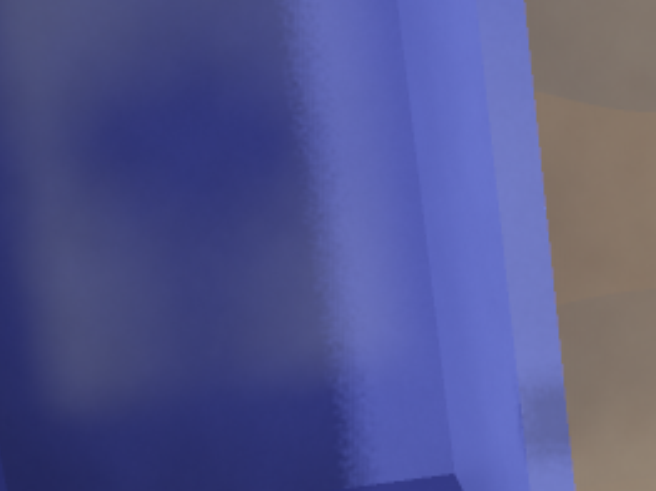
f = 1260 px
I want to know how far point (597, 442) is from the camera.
Approximately 22.8 centimetres.

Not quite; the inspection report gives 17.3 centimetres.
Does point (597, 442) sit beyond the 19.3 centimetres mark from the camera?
No.

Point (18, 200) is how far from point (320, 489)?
Approximately 5.5 centimetres.

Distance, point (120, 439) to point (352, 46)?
Approximately 5.9 centimetres.

